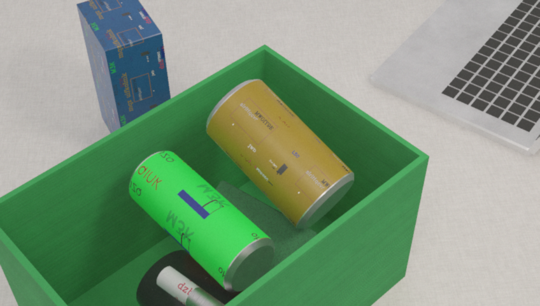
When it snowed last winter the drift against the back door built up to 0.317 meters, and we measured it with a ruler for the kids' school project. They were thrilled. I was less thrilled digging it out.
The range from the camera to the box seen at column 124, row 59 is 0.763 meters.
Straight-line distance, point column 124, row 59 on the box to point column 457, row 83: 0.405 meters.
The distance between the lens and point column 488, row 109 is 0.901 meters.
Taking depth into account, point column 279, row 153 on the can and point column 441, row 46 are 0.433 meters apart.
